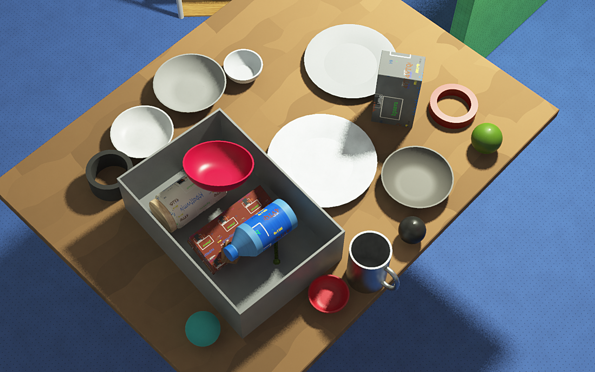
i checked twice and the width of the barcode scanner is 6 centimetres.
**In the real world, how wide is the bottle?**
7 centimetres

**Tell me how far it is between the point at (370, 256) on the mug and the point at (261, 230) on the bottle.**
25 centimetres

